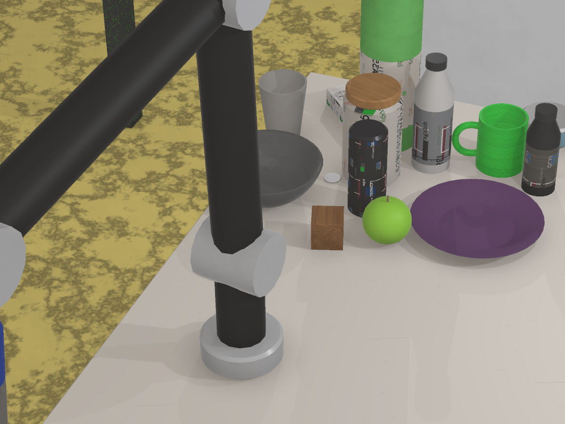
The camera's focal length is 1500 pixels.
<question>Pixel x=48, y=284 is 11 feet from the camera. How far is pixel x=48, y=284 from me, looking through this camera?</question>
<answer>11 feet</answer>
